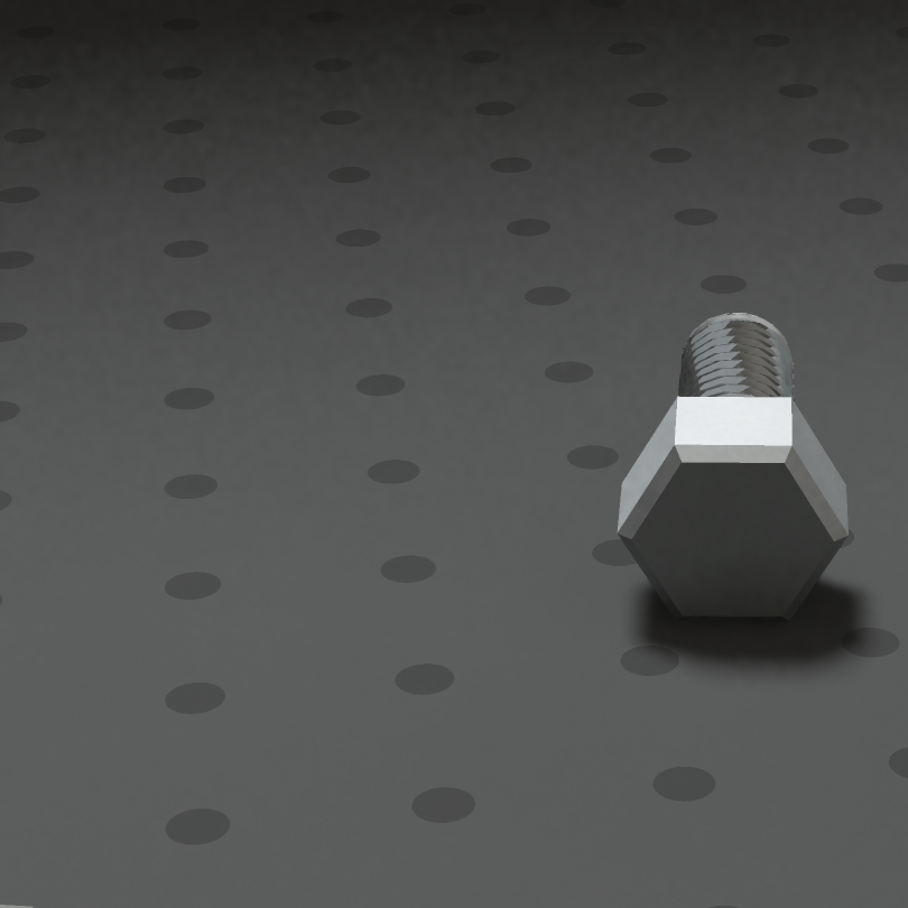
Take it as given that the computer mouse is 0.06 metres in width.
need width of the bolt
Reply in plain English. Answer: Looks like 0.027 metres.
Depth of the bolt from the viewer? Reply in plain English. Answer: Depth: 0.368 metres.
